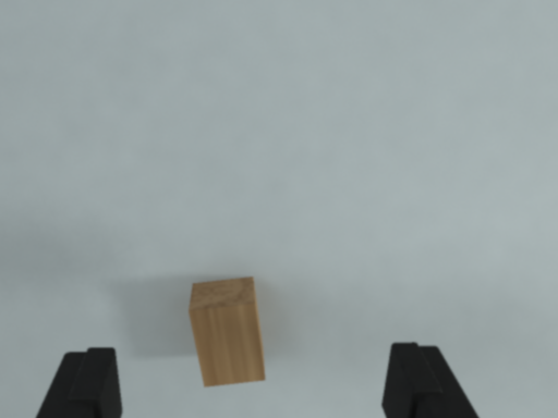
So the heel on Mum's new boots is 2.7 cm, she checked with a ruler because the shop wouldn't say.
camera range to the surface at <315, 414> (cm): 25.4
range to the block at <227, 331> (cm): 20.2
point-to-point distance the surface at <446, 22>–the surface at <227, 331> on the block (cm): 14.6
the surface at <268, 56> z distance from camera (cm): 17.6
